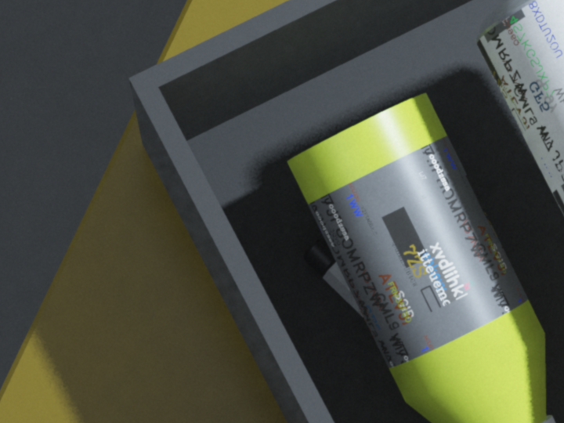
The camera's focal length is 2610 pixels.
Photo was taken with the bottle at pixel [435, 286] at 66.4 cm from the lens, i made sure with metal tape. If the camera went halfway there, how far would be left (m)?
0.332

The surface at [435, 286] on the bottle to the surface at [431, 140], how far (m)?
0.038

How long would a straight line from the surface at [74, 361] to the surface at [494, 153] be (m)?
0.13

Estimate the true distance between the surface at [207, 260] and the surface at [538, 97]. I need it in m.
0.112

